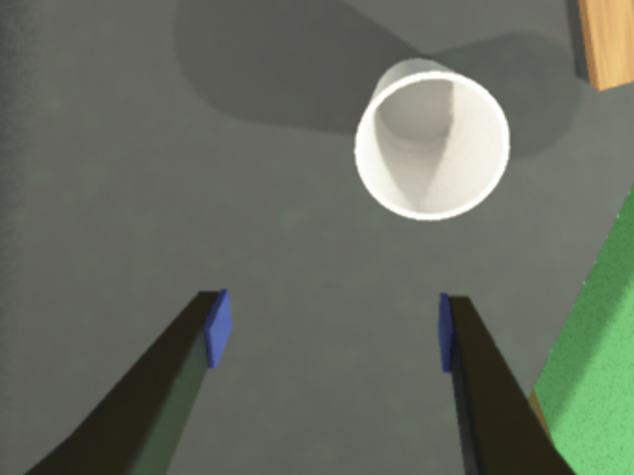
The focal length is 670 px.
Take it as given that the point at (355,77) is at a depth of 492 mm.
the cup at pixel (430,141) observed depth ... 500 mm.
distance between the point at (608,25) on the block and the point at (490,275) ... 216 mm.
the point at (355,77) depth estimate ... 492 mm.
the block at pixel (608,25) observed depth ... 446 mm.
